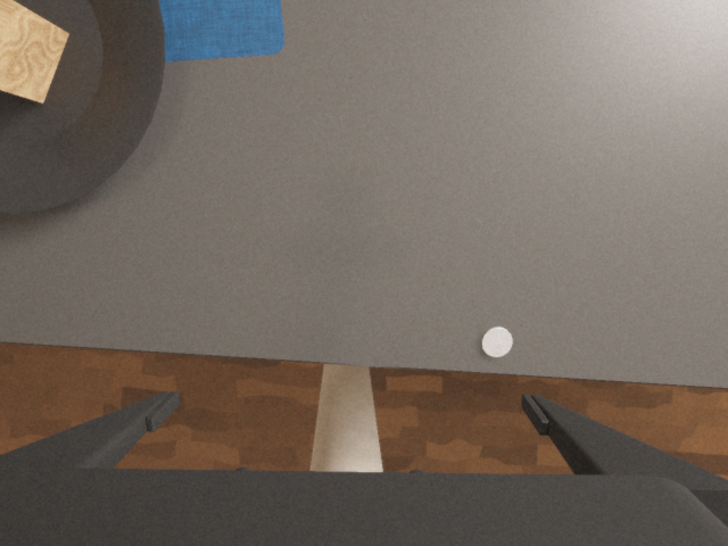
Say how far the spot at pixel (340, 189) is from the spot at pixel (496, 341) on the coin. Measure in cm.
~15.7 centimeters

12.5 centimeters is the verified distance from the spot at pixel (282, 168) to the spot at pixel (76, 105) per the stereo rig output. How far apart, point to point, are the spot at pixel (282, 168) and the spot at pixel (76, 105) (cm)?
12.5 centimeters

